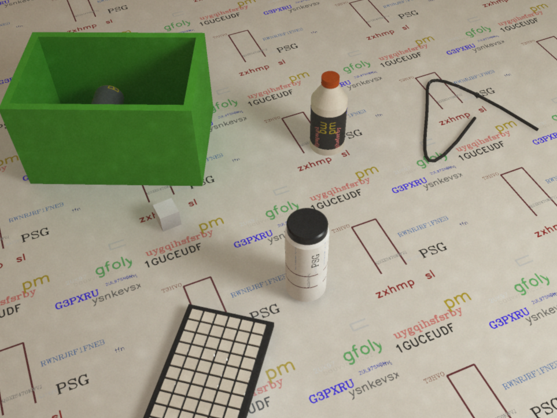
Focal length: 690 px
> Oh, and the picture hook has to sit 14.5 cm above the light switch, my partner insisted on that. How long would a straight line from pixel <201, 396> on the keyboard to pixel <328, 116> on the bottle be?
roughly 50.5 cm
